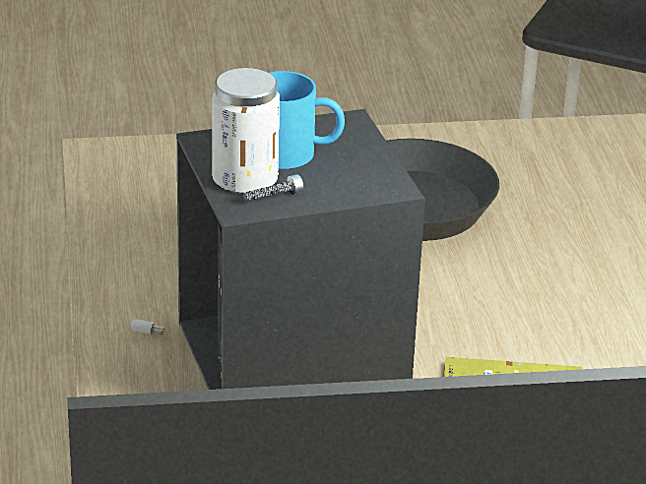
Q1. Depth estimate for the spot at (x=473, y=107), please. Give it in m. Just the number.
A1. 5.08

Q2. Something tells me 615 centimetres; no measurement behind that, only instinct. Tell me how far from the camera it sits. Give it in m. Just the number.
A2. 5.08

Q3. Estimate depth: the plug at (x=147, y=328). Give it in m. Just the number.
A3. 2.66

